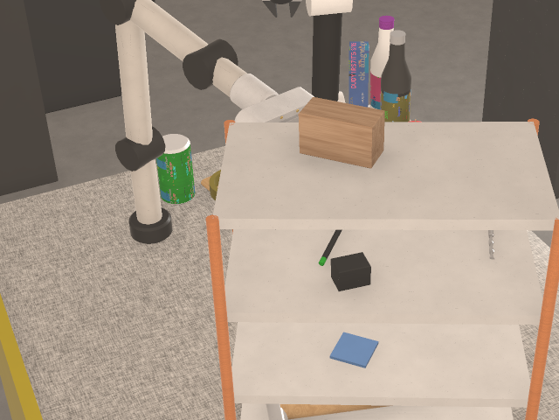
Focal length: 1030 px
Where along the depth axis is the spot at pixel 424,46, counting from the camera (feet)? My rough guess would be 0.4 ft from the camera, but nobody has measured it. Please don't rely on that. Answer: Roughly 12.9 ft
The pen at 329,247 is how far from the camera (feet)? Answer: Roughly 4.4 ft
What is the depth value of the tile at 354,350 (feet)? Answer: Roughly 4.5 ft
